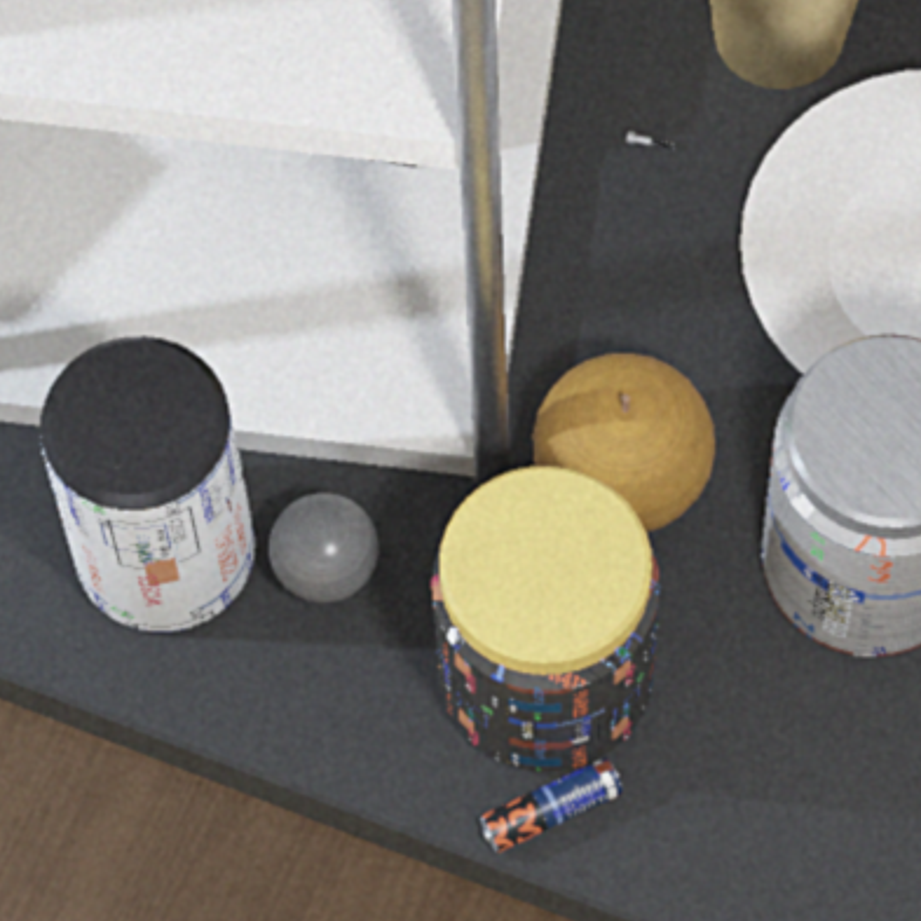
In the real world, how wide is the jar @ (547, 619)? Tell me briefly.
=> Edge to edge, the jar @ (547, 619) spans 0.07 metres.
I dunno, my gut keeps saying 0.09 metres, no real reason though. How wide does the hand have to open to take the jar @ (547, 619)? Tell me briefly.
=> The span of the jar @ (547, 619) from edge to edge is 0.07 metres.
